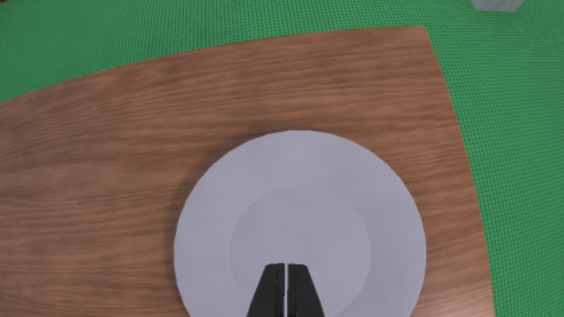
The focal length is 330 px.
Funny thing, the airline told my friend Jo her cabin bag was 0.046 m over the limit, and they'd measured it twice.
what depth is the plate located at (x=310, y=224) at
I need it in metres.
0.291 metres.

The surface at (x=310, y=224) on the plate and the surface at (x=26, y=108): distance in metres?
0.389 metres.

